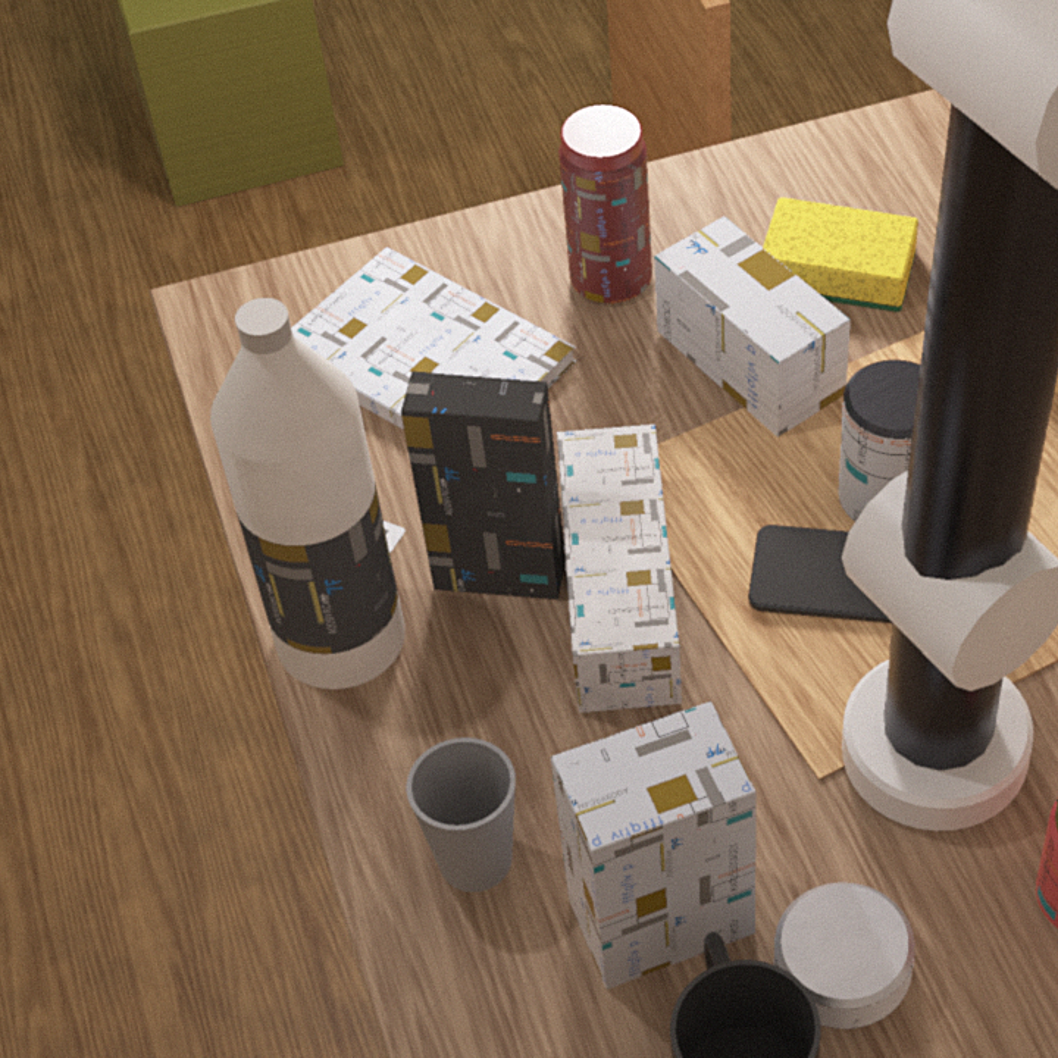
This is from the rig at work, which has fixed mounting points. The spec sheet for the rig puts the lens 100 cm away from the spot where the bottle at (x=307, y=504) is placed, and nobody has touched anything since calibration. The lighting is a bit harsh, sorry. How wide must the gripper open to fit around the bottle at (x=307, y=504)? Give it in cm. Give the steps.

Distance = 100.0 cm (given)
Edges: (237, 511), (371, 473)
Apparent size = sqrt((371 - 237)**2 + (511 - 473)**2) = 139 px
Focal length ~ 2130 px
Actual size = distance * apparent size / focal length = 100.0 * 139 / 2130 = 6.5 cm
